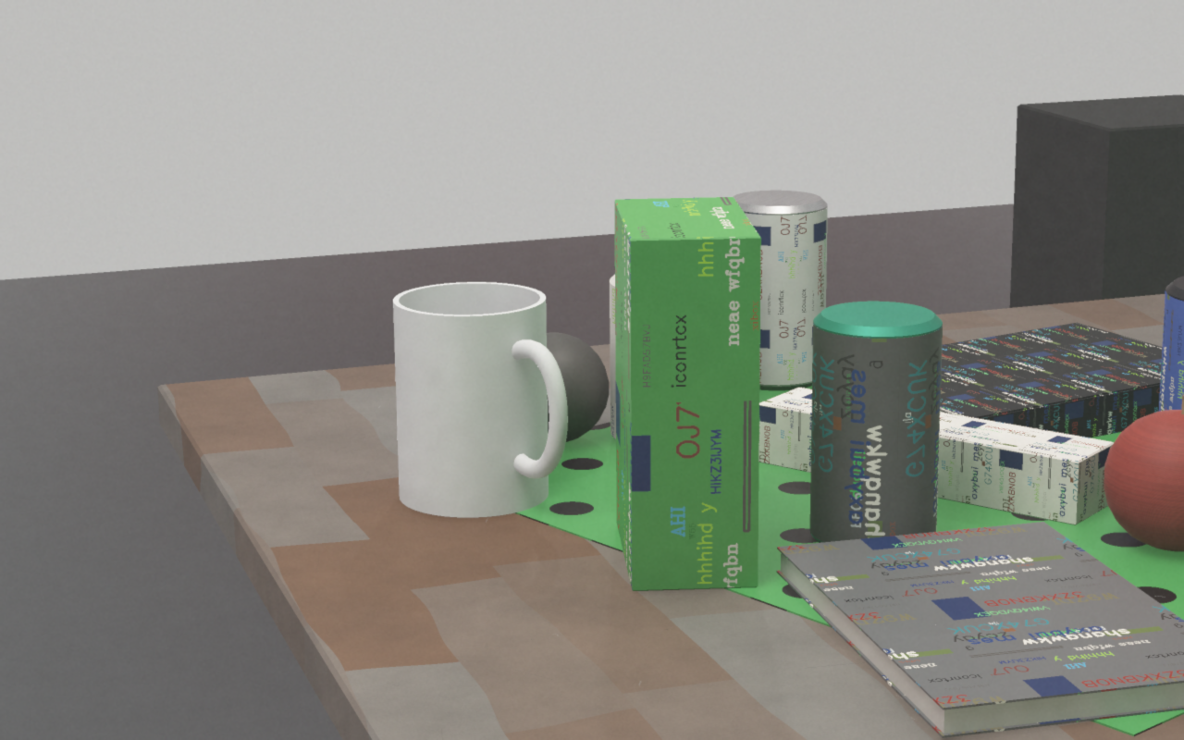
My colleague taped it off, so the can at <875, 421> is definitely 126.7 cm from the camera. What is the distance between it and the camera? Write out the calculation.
Distance = 126.7 cm (your figure)
There's nothing to calculate: the depth is 126.7 cm.
